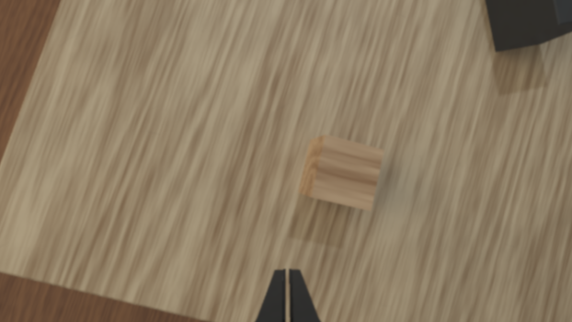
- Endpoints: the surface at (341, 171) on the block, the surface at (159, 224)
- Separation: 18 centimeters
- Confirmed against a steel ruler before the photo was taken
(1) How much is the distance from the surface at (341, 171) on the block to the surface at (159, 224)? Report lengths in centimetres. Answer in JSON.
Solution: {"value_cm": 18}
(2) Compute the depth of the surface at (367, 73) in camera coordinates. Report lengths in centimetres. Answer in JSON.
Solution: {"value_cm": 35.1}
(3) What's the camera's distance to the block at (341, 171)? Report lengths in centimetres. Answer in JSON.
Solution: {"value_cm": 28.6}
